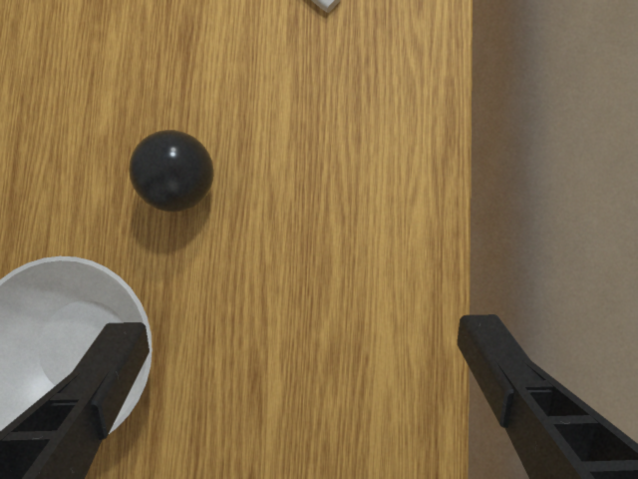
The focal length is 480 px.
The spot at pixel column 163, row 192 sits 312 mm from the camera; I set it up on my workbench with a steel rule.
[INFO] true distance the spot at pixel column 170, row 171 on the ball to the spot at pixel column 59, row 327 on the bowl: 149 mm.
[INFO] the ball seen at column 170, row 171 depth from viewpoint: 308 mm.
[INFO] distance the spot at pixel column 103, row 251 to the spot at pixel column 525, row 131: 337 mm.
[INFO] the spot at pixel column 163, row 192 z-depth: 312 mm.
